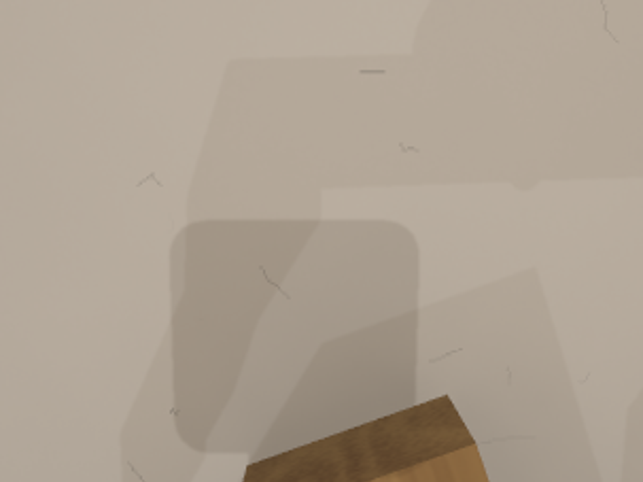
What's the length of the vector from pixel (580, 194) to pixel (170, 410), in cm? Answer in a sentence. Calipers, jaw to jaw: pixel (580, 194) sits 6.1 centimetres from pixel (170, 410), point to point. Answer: No need to estimate: it's 6.1 centimetres.
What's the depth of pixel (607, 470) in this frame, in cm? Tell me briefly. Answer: Depth: 9.9 centimetres.
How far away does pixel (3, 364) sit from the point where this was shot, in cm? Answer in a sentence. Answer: The depth is 9.8 centimetres.
